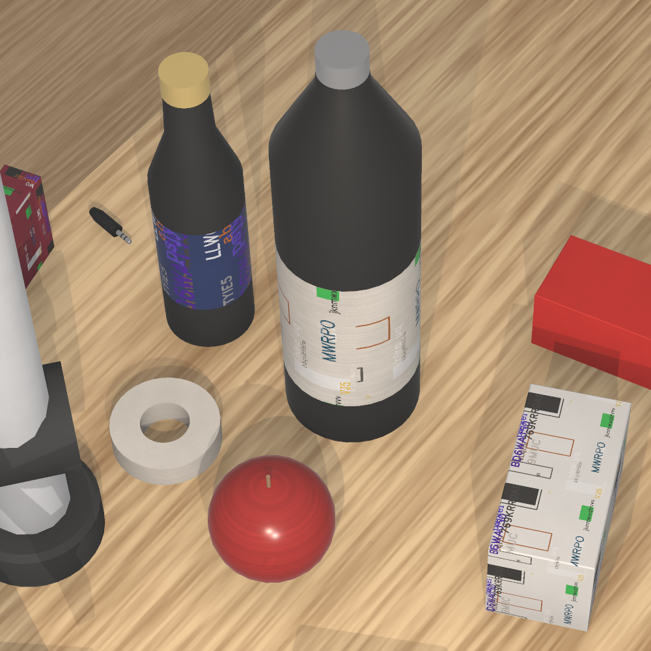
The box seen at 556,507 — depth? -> ~131 cm
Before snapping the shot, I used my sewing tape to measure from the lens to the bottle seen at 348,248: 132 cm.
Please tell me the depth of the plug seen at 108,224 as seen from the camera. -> ~159 cm
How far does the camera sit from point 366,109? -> ~127 cm
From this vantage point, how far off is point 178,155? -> ~140 cm
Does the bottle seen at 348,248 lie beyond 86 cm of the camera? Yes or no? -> Yes
